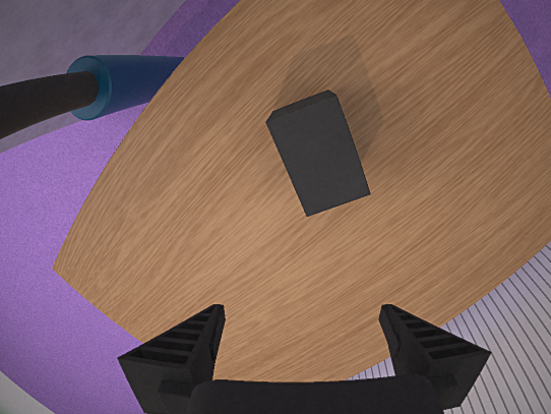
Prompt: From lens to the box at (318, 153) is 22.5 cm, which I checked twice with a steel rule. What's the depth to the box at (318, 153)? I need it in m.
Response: 0.225 metres.

